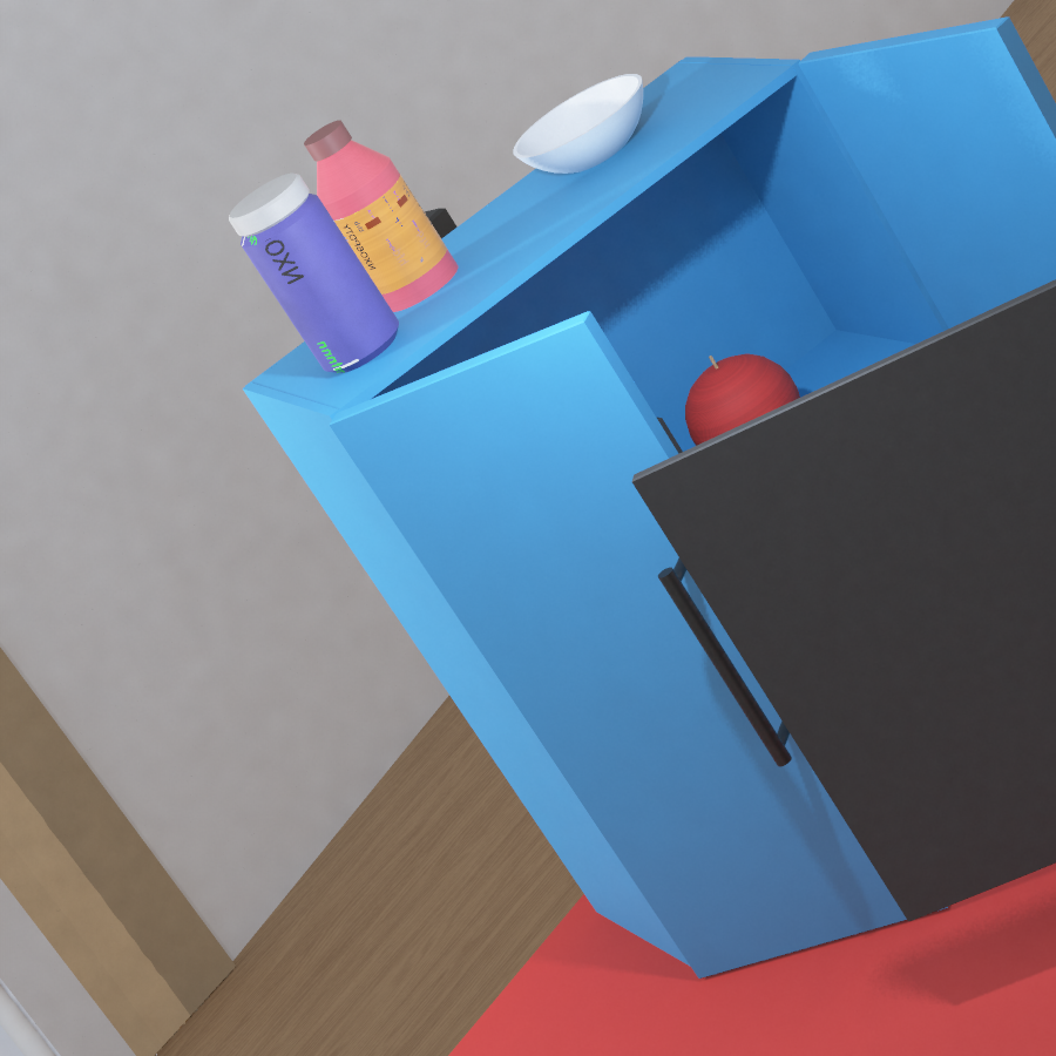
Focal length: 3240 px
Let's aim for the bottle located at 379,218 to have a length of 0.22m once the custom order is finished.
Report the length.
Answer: 0.13m.
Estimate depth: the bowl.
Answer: 2.31m.
